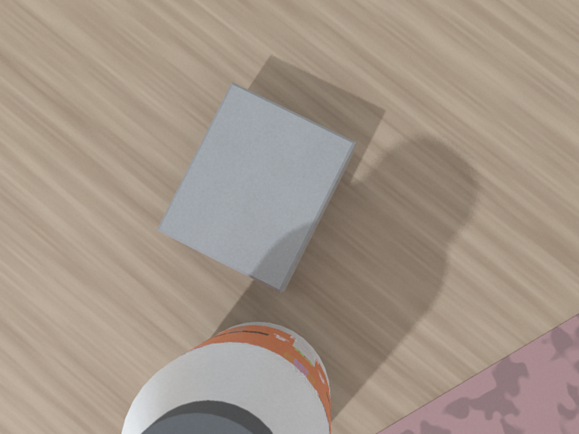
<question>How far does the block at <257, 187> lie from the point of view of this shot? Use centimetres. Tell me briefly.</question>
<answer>That's 22.5 centimetres.</answer>
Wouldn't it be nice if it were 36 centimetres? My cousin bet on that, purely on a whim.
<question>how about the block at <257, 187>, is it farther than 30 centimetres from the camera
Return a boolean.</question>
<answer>False</answer>
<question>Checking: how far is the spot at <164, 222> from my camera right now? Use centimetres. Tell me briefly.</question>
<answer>The camera is 22.6 centimetres from the spot at <164, 222>.</answer>
